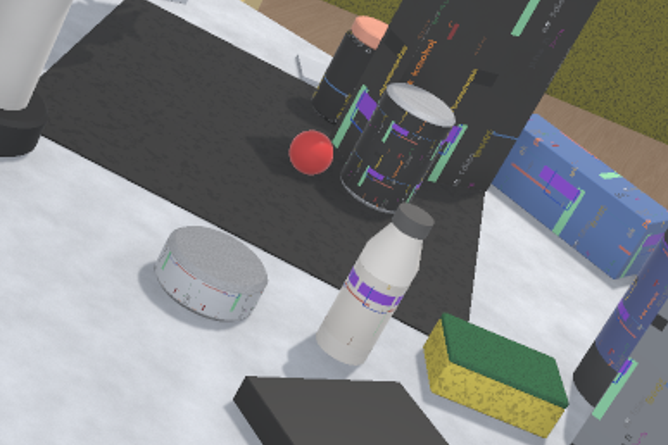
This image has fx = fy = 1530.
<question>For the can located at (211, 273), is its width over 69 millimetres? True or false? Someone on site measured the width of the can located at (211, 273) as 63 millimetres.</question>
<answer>False</answer>
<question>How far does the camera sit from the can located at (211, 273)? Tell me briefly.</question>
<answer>That's 887 millimetres.</answer>
